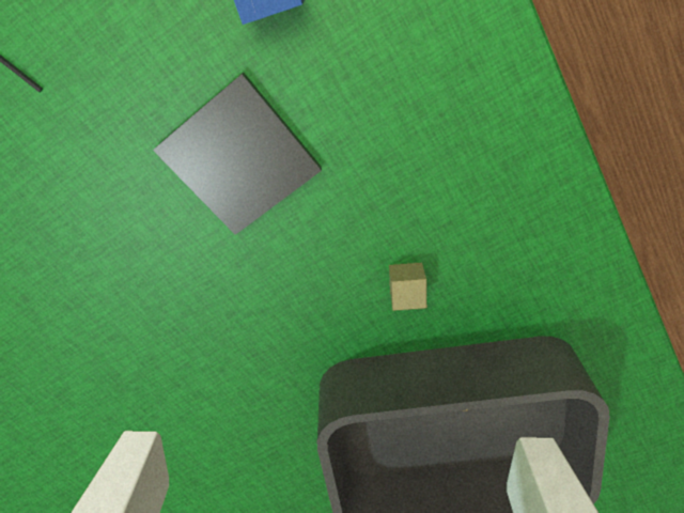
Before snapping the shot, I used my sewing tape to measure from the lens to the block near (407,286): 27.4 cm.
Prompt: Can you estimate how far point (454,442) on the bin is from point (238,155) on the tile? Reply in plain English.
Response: 22.9 cm

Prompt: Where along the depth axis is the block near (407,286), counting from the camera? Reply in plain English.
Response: That's 27.4 cm.

